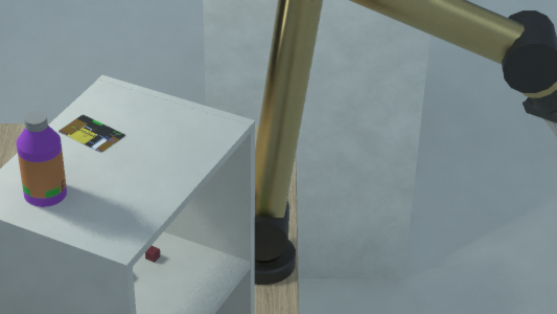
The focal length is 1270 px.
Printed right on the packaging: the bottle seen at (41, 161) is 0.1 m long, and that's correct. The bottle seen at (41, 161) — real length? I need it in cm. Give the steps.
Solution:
Physical size = 10.0 cm (your figure)
There's nothing to calculate: the length is 10.0 cm.
